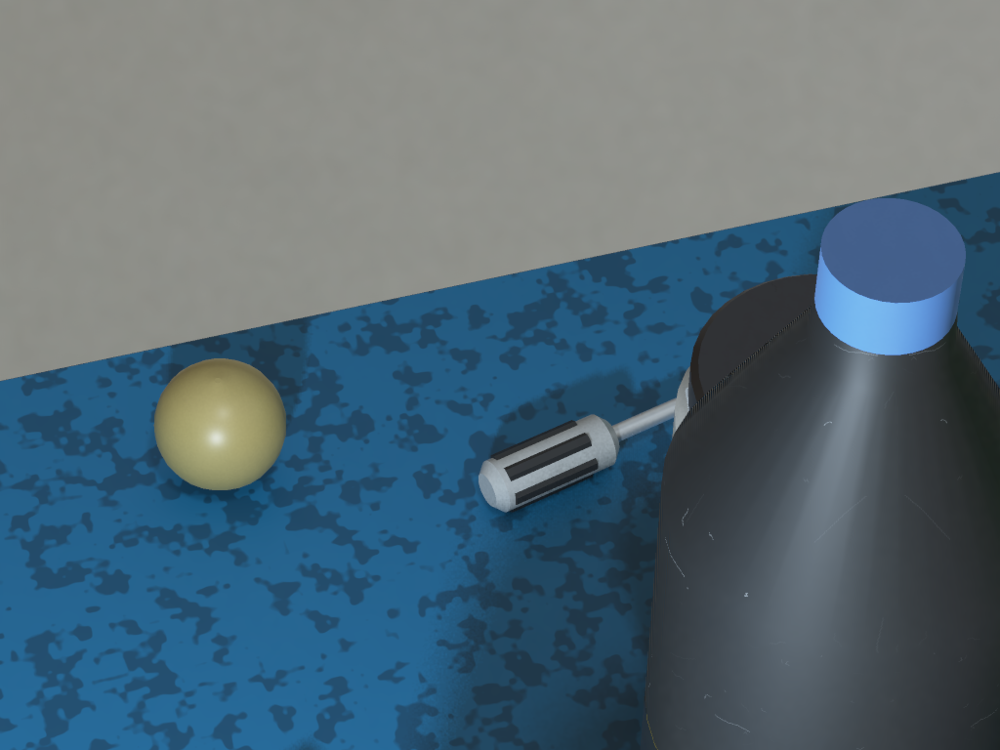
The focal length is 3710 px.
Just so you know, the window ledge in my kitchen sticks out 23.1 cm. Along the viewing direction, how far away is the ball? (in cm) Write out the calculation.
Actual size ≈ 3.9 cm
Opposite edges: (154, 424), (285, 424)
Size in the image = 285 - 154 = 131 px
Depth = focal length * actual size / size in the image = 3710 * 3.9 / 131 = 110.5 cm
